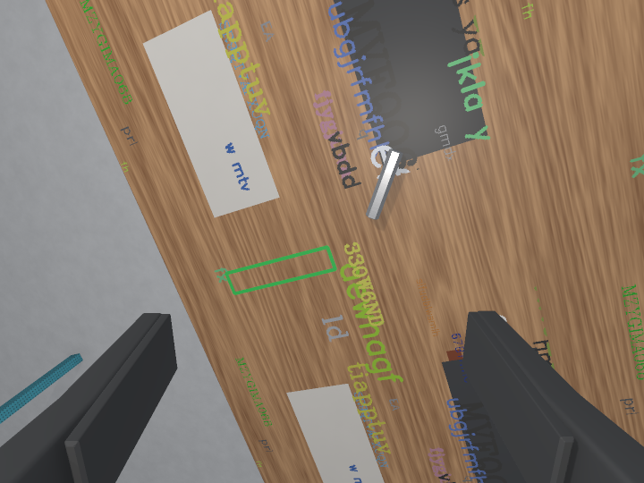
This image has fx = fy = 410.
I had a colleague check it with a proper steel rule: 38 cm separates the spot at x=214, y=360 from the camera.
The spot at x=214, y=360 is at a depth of 38 cm.
